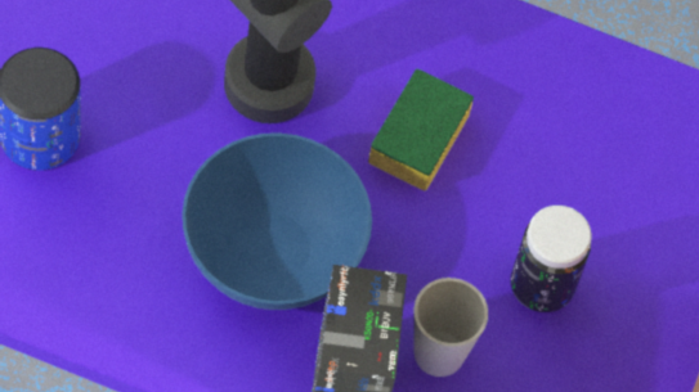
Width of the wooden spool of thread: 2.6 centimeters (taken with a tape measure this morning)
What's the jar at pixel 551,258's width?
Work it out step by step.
Distance from the camera ≈ 250.7 cm
Edge pixels: (519, 248), (582, 269)
Apparent span = √((582 - 519)² + (269 - 248)²) = 66 px
Focal length ≈ 2800 px
True span = distance from the camera · apparent span / focal length = 250.7 · 66 / 2800 = 5.9 cm
